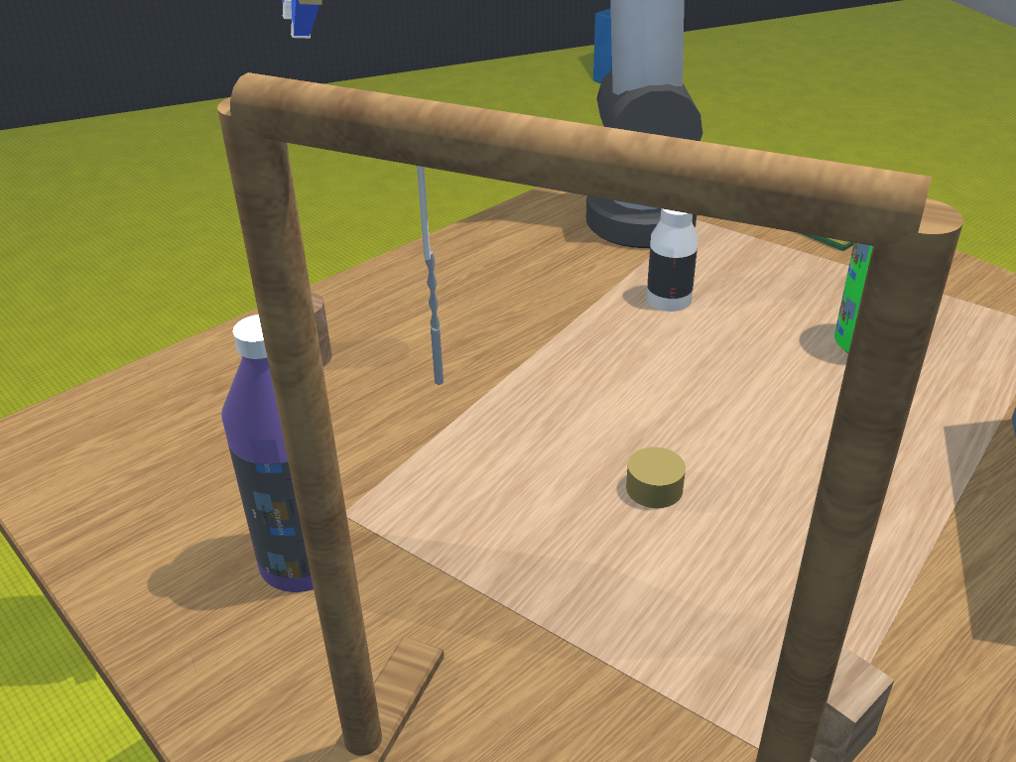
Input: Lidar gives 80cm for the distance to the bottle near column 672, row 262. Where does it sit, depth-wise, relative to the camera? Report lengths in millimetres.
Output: 800 mm
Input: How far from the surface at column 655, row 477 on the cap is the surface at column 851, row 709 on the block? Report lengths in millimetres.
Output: 202 mm
